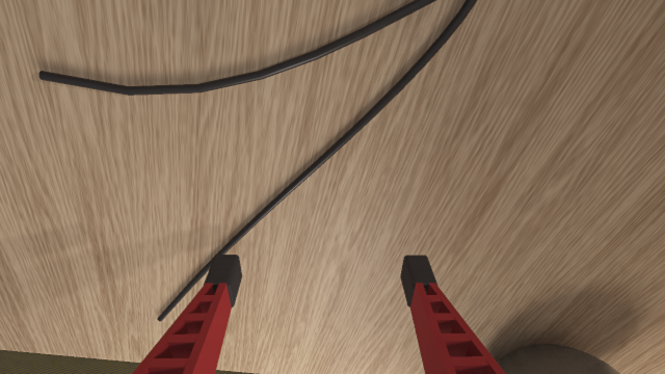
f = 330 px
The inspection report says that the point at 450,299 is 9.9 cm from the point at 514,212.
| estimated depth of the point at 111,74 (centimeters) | 17 |
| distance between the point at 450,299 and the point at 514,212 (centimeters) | 9.9 |
